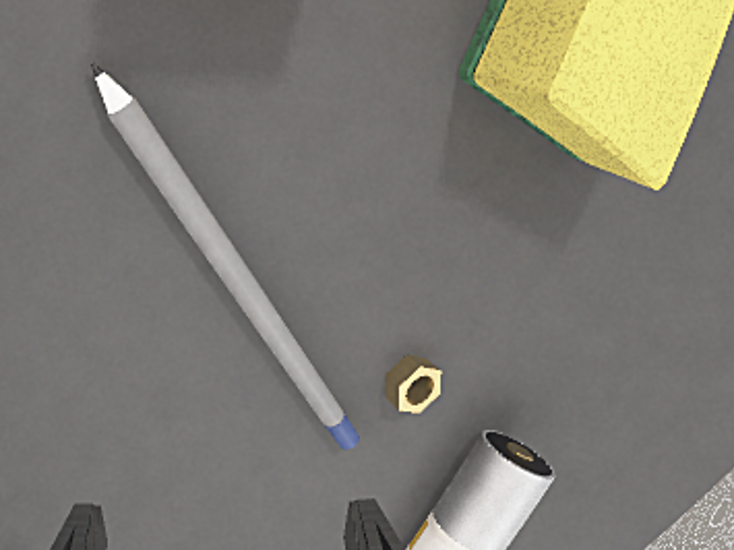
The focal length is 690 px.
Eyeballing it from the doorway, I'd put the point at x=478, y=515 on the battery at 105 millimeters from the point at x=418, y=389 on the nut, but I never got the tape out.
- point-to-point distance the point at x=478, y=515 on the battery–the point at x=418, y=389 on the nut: 56 millimeters
